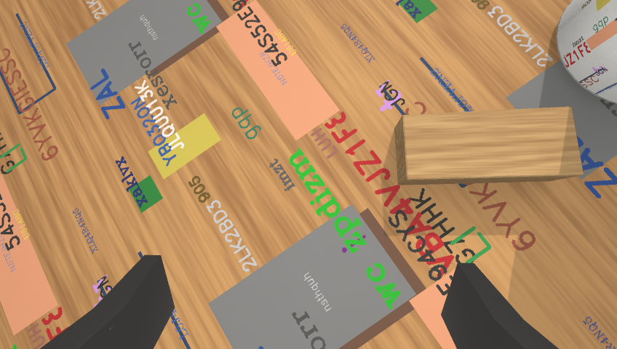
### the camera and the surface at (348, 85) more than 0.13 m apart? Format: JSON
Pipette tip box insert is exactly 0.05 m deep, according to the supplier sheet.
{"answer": true}

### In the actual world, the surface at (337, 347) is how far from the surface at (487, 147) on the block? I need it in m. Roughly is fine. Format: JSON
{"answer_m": 0.12}

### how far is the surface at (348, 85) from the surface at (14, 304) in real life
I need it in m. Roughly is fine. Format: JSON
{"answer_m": 0.24}

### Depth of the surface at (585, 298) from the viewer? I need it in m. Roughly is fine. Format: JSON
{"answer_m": 0.13}

